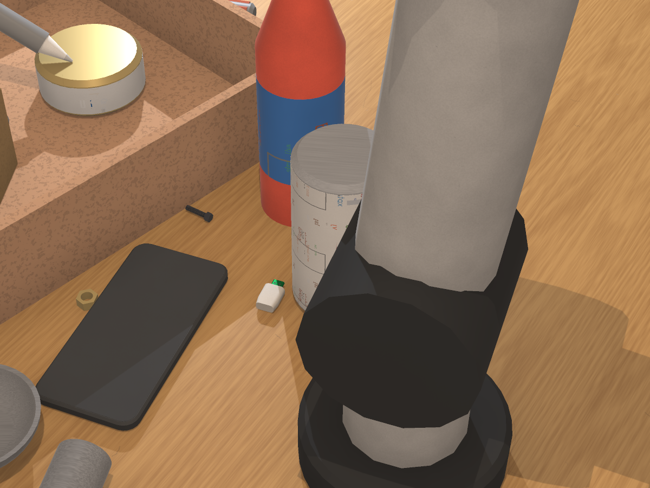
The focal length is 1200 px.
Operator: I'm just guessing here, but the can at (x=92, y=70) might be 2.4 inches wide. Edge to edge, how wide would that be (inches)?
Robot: 3.3 inches
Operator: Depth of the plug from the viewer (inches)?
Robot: 31.7 inches
